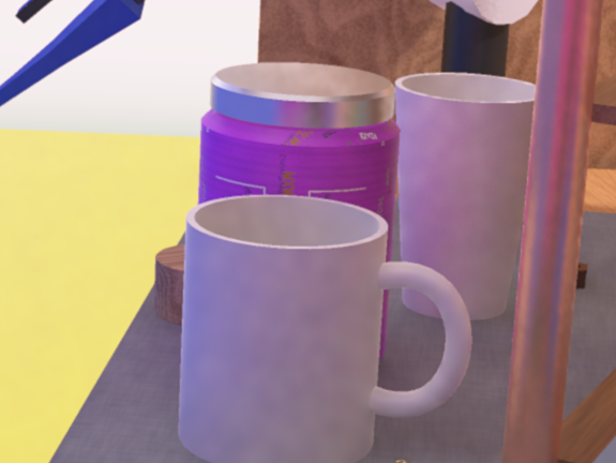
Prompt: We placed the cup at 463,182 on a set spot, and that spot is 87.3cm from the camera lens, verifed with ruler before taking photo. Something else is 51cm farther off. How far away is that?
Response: 138.3cm.

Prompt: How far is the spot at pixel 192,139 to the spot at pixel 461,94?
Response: 457.7cm.

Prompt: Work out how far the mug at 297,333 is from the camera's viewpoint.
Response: 68.3cm.

